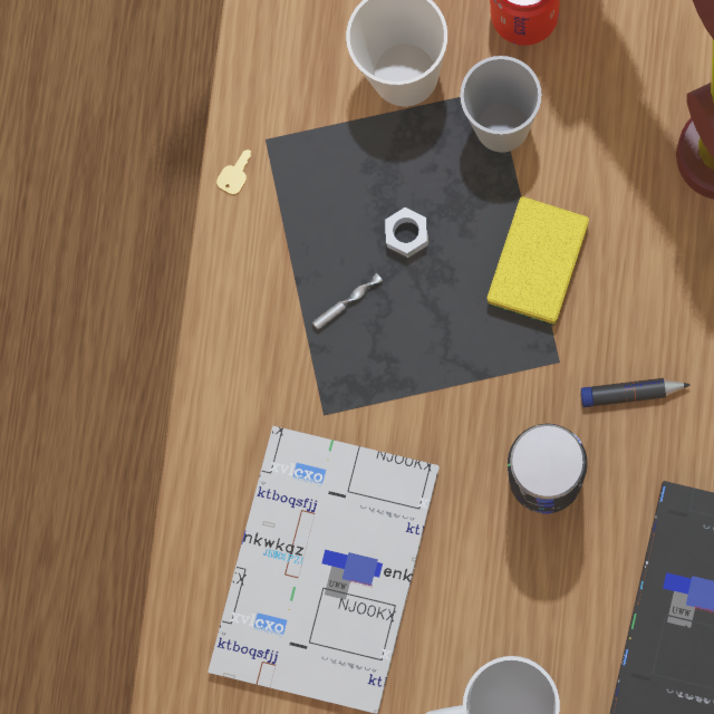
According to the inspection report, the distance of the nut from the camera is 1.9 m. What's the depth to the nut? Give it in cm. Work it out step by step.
Distance ≈ 190.0 cm (your figure)
There's nothing to calculate: the depth is 190.0 cm.
